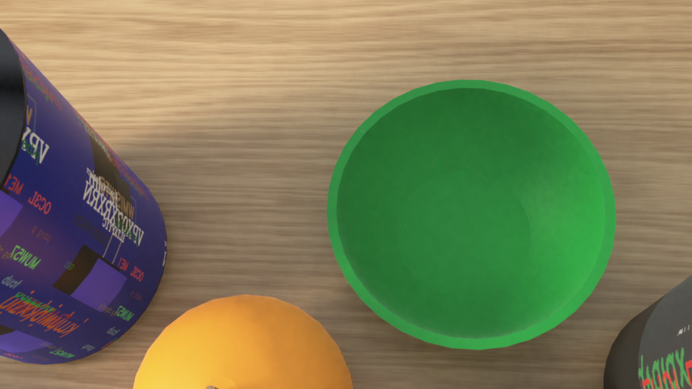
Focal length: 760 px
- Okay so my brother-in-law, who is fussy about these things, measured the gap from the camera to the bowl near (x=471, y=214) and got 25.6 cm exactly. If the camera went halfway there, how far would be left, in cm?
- That would be 12.8 cm.
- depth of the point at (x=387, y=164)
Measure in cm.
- 25.5 cm.
